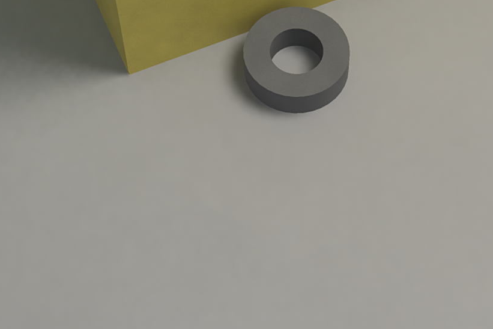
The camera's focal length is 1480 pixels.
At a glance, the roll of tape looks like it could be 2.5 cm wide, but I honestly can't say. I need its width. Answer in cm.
6.2
